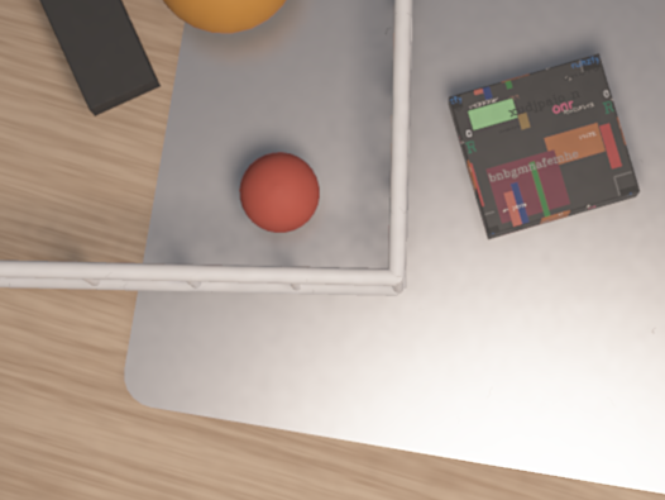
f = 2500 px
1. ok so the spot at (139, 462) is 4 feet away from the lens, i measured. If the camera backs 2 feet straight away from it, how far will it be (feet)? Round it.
It works out to 6 feet.
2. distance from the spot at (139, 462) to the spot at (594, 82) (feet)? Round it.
I get 1 foot.
